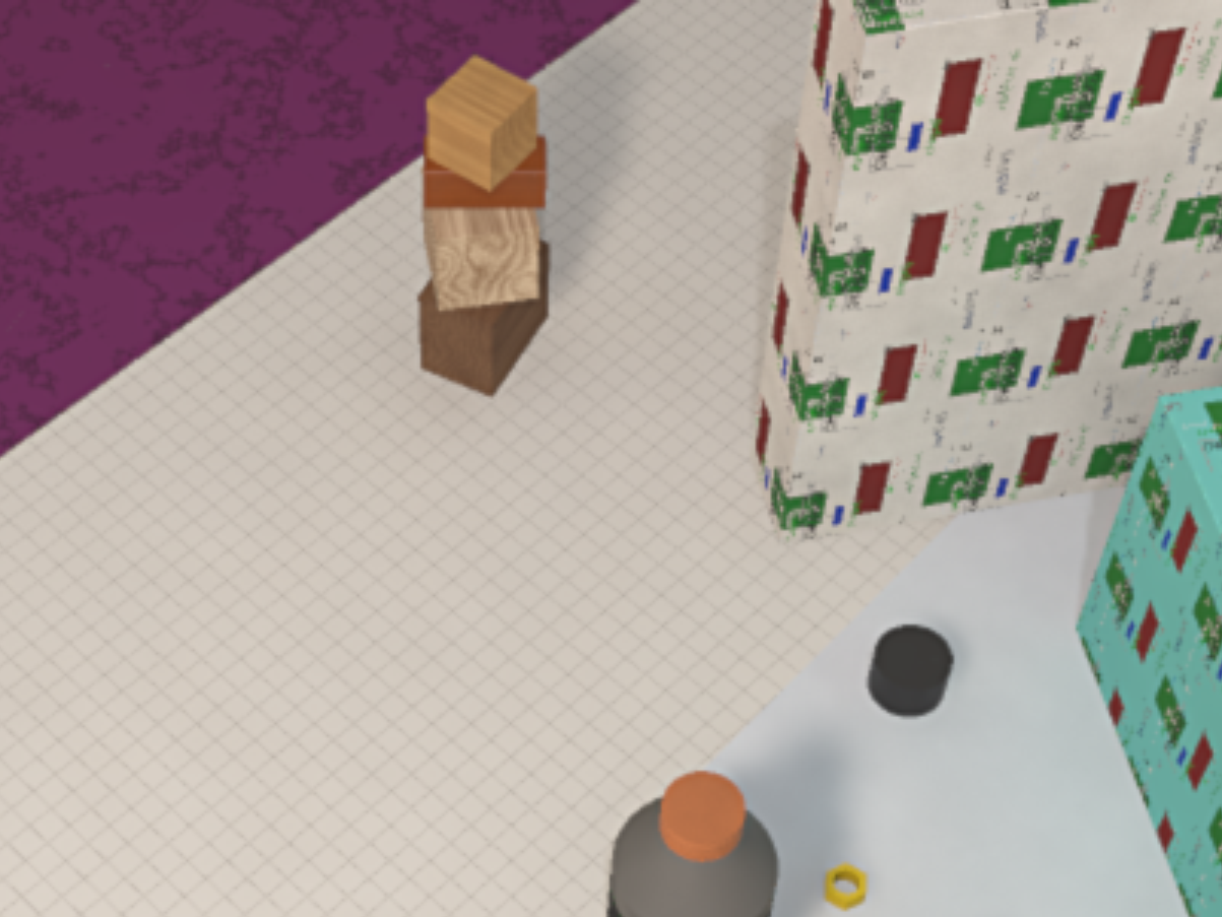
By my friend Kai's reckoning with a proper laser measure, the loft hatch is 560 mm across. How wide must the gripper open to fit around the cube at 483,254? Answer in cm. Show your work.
Distance ≈ 107.6 cm
Edge pixels: (428, 260), (537, 260)
Apparent size = 537 - 428 = 109 px
Focal length ≈ 2420 px
Physical size = distance * apparent size / focal length = 107.6 * 109 / 2420 = 4.8 cm
